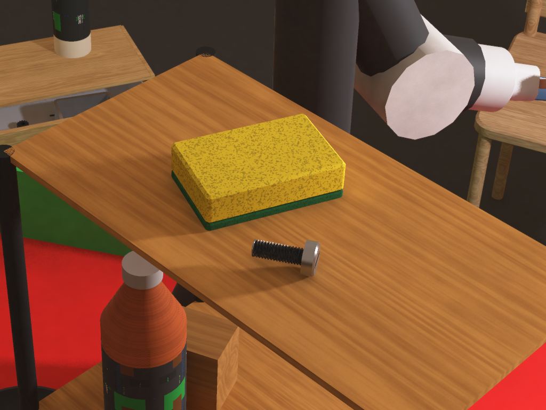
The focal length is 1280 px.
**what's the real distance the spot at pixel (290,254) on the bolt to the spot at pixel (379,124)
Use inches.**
approximately 100.6 inches

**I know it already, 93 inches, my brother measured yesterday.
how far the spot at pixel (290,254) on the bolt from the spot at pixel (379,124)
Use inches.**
93 inches

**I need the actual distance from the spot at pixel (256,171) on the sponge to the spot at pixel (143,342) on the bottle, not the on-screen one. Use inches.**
approximately 6.4 inches

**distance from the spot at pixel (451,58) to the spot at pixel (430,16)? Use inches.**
approximately 97.8 inches

